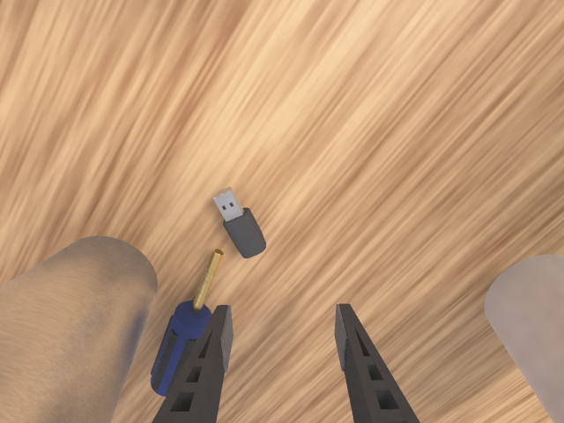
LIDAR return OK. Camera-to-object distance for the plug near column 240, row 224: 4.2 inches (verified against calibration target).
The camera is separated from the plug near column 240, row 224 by 4.2 inches.
